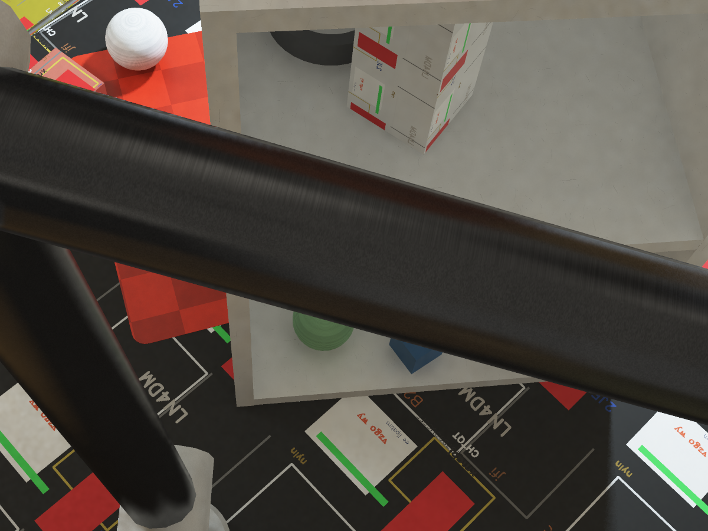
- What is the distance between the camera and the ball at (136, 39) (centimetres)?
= 106.6
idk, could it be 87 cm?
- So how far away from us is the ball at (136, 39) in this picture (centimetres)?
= 106.6
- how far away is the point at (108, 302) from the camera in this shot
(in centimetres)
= 99.9
